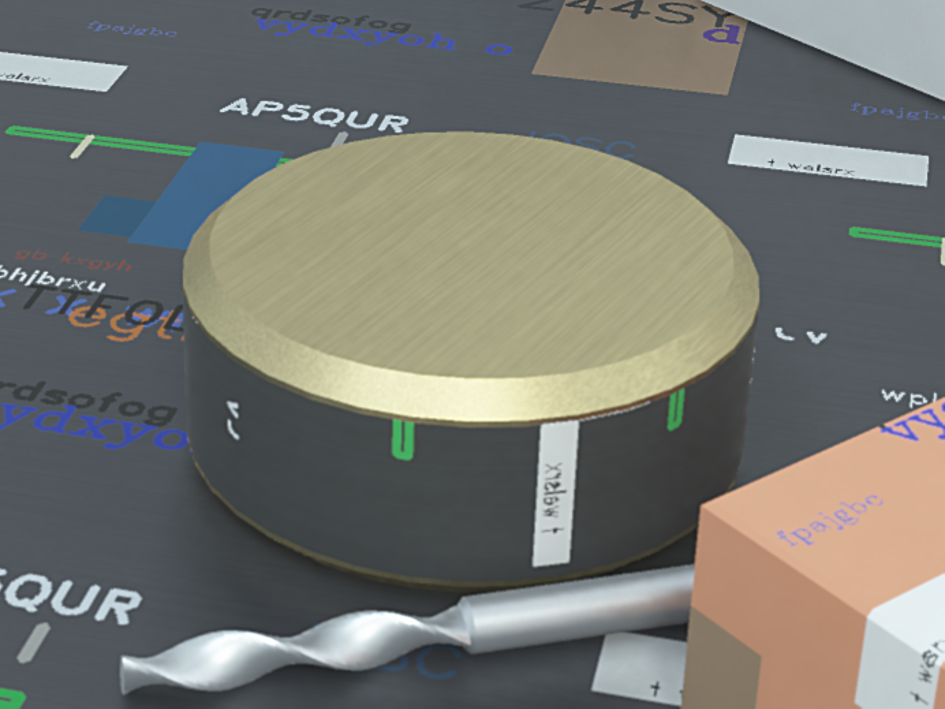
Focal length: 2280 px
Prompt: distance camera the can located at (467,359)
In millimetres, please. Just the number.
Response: 307

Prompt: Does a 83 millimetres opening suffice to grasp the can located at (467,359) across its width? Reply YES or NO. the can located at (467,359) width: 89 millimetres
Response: NO

